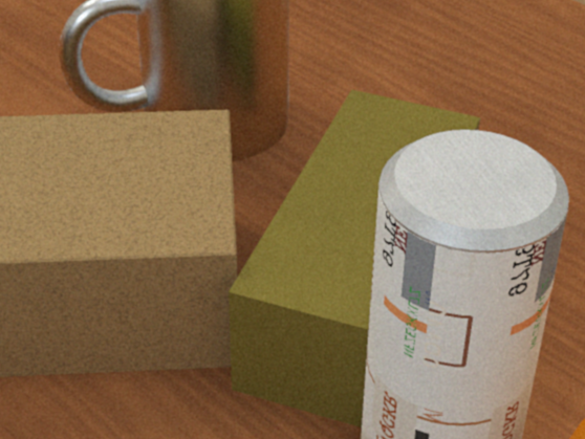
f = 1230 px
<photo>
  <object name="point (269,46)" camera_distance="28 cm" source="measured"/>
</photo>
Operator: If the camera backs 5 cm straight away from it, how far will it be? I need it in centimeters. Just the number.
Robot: 33
